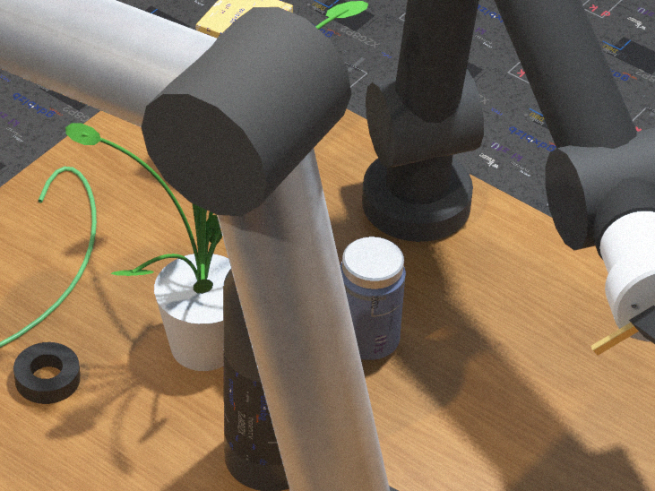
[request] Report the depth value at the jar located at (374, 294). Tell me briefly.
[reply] Somewhere near 6.4 feet.
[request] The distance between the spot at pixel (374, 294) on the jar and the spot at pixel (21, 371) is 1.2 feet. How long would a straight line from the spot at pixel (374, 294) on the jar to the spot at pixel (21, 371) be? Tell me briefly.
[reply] No need to estimate: it's 1.2 feet.
